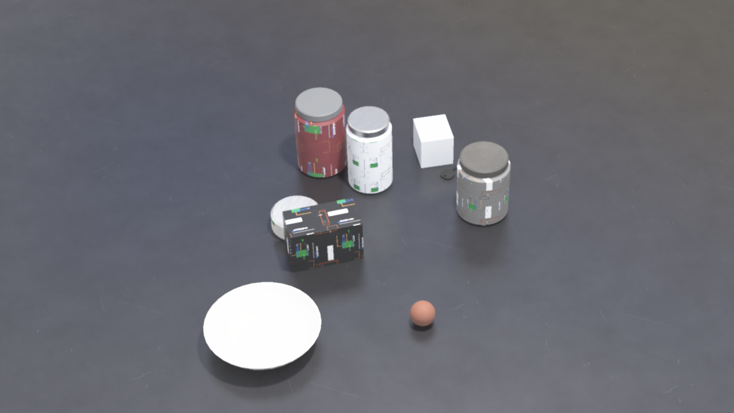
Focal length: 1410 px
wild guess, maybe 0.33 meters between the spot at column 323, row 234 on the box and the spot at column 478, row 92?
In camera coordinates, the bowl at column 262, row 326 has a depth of 2.22 meters.
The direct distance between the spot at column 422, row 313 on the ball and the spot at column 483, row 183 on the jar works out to 0.26 meters.
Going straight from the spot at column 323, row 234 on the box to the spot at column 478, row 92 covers 0.54 meters.
